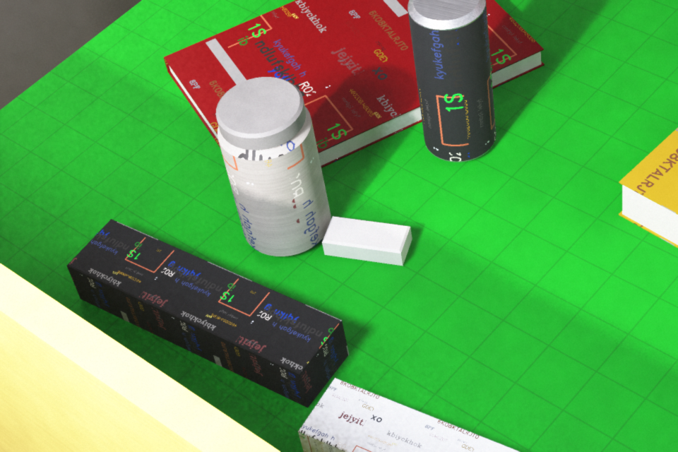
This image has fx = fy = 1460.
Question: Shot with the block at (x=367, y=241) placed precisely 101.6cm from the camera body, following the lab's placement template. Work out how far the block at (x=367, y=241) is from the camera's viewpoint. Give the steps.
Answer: Distance from the camera ≈ 101.6 cm (as stated)
No estimate is needed, so the answer is 101.6 cm.
